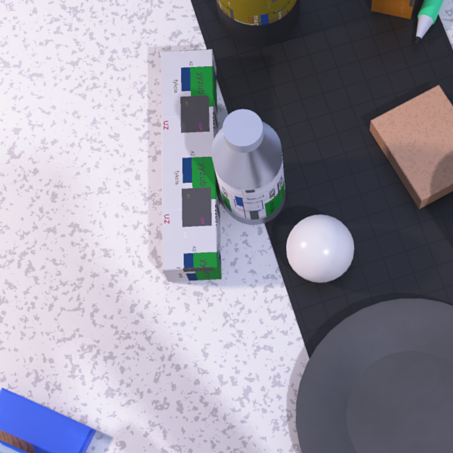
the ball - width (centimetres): 5.5
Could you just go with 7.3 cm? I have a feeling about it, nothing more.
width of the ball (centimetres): 5.5
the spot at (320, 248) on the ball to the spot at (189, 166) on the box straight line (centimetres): 13.6
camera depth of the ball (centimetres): 85.7
